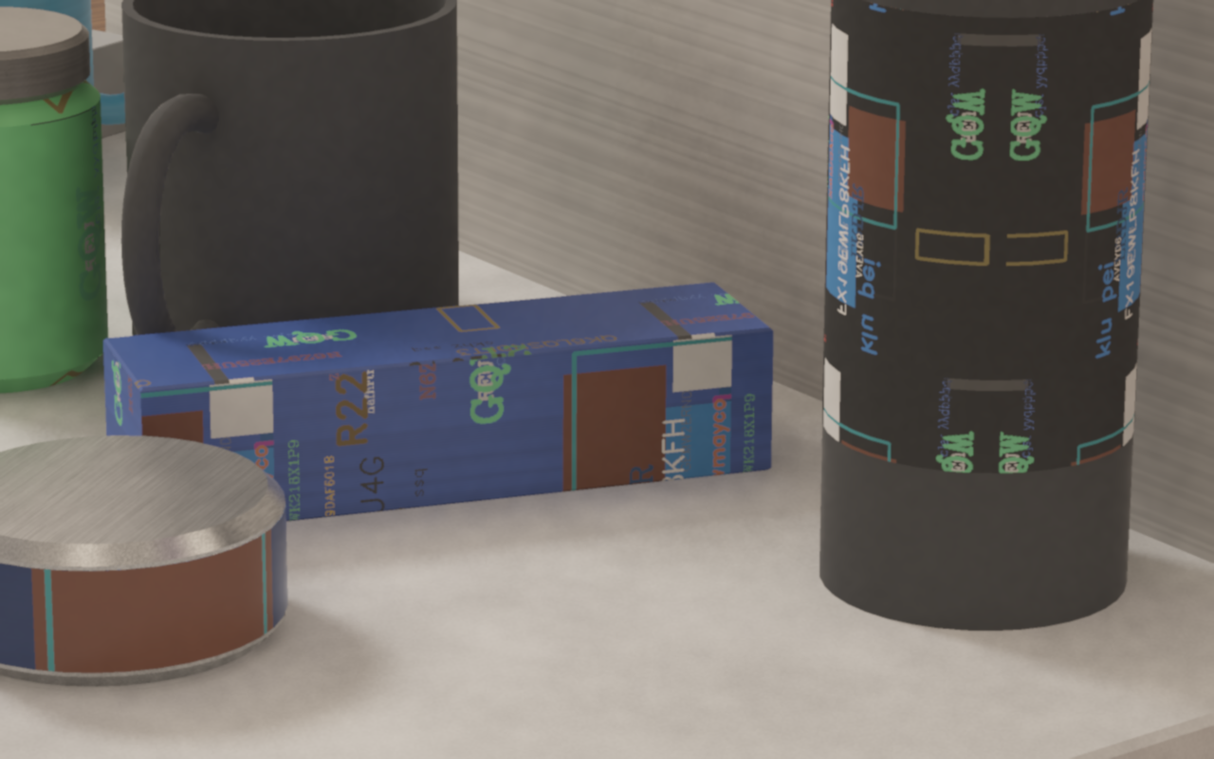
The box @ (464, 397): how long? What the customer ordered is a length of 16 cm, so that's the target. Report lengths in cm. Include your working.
Depth ~ 108.9 cm
Endpoints: (136, 435), (772, 376)
Size in the image = sqrt((772 - 136)**2 + (435 - 376)**2) = 639 px
Focal length ~ 4240 px
Physical size = depth * size in the image / focal length = 108.9 * 639 / 4240 = 16.4 cm
